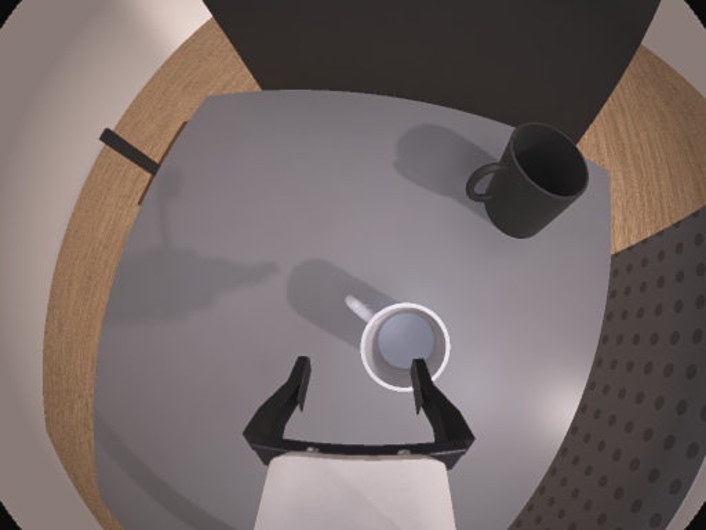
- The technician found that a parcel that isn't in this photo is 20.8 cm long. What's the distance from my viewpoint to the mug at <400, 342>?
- About 28.2 cm from the camera.
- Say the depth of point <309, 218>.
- Roughly 34.6 cm.
